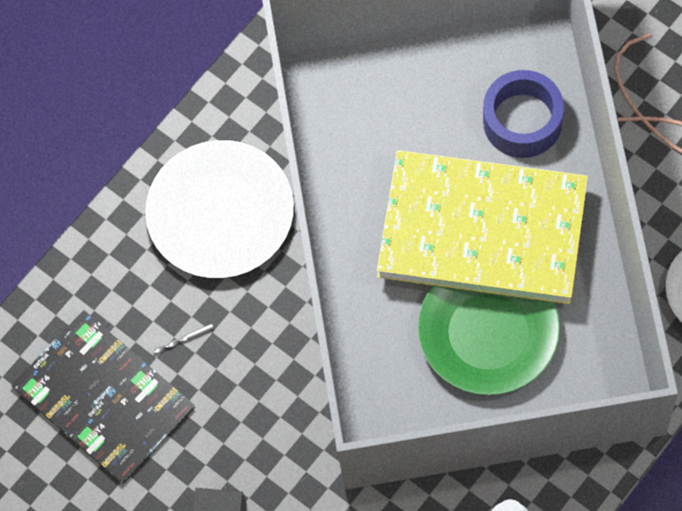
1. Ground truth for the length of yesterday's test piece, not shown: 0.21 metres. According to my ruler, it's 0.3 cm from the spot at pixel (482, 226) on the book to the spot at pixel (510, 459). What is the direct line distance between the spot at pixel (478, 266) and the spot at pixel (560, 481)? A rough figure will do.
0.3 metres
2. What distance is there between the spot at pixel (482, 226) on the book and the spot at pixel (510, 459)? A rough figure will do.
It looks closer to 0.3 metres, so I'd double-check that 0.3 cm.
